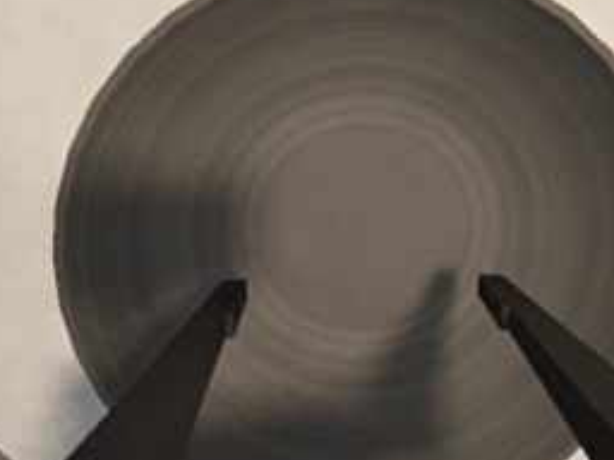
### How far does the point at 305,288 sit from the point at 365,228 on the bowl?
35 mm.

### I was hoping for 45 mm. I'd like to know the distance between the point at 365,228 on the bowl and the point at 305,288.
35 mm.

